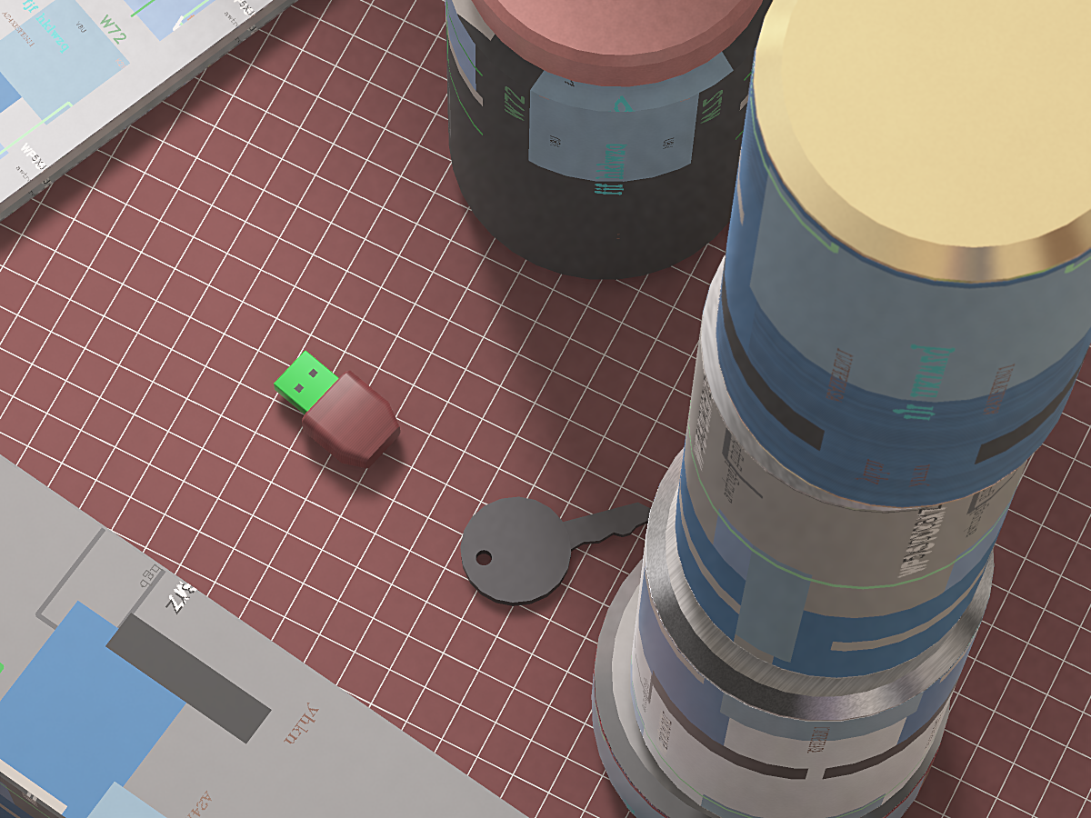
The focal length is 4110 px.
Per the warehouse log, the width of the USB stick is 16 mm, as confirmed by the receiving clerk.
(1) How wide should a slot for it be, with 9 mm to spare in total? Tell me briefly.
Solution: That would be 25 mm.
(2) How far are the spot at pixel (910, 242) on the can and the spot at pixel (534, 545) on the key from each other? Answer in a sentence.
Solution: Taking depth into account, the spot at pixel (910, 242) on the can and the spot at pixel (534, 545) on the key are 328 mm apart.
